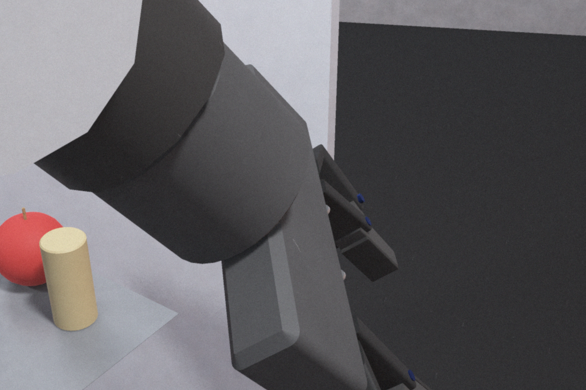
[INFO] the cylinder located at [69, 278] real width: 3.2 cm
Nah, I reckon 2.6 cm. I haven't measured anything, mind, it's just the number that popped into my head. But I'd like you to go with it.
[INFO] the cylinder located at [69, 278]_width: 3.2 cm
